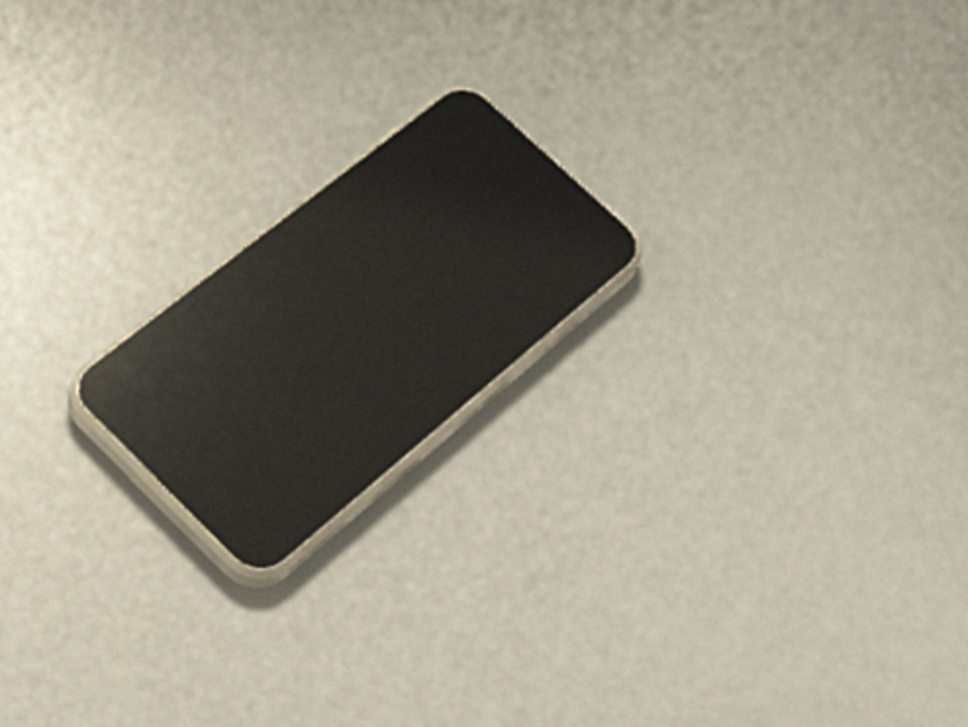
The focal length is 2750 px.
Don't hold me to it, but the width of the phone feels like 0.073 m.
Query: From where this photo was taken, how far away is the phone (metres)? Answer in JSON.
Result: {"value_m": 0.682}
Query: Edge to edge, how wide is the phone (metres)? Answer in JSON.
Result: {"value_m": 0.072}
